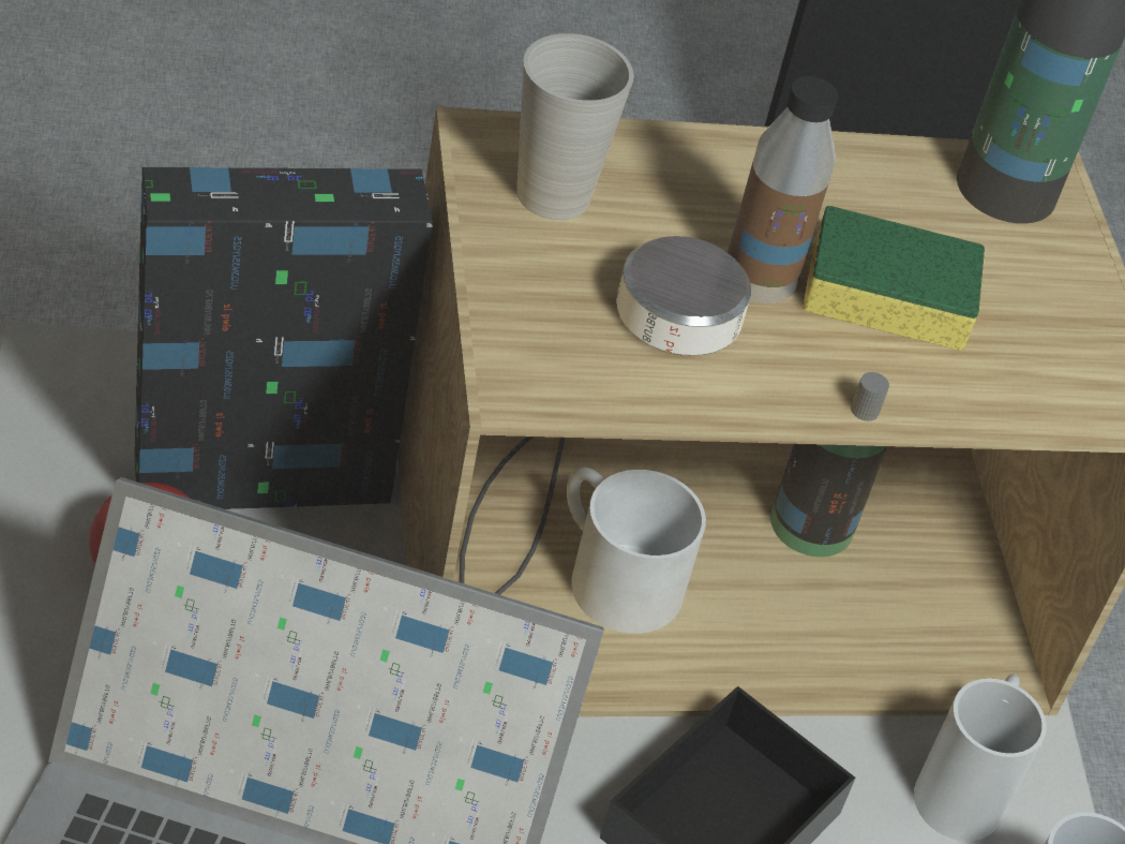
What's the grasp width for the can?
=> 0.08m
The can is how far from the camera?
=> 1.44m
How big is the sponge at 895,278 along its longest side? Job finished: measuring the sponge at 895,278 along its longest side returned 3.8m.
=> Roughly 0.11m. The 3.8m figure must have the wrong number or unit.
